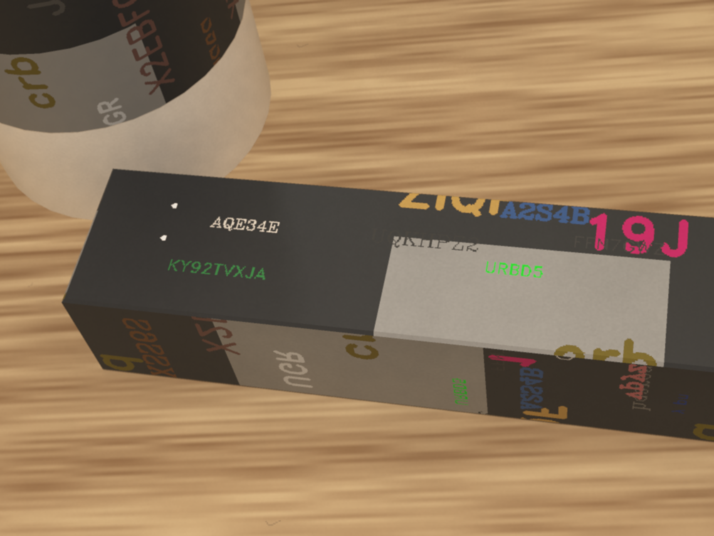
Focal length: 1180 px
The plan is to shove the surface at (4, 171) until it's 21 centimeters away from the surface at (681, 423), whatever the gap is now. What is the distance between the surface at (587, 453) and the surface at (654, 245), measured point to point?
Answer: 5.4 centimeters
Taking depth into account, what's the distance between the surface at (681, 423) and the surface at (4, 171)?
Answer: 21.5 centimeters
